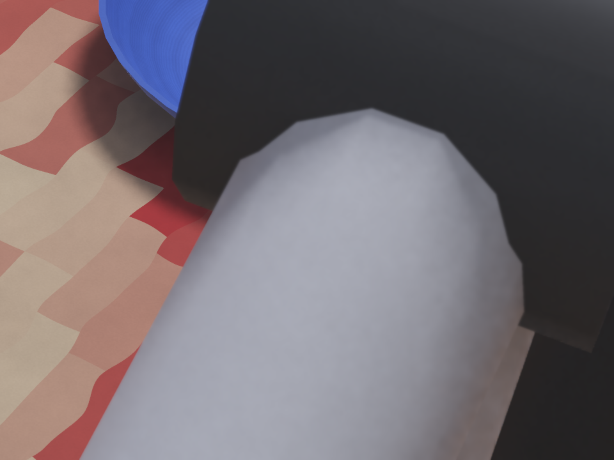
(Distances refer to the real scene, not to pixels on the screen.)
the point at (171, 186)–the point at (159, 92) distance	4 cm
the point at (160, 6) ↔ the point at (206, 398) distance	61 cm
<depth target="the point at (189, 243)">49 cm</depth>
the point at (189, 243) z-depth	49 cm
